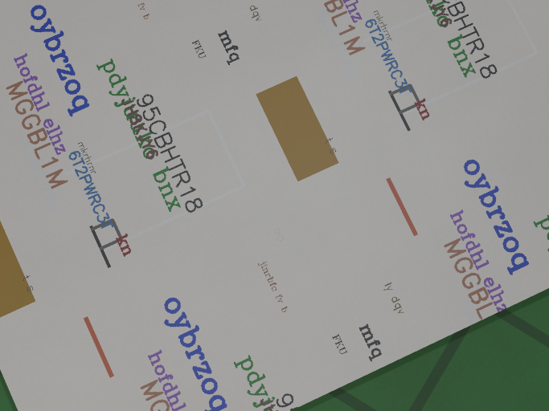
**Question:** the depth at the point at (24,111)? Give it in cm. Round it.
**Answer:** 36

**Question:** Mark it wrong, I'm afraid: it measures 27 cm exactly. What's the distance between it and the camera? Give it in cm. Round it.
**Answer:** 27

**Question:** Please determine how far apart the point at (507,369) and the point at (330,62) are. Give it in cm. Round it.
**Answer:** 7

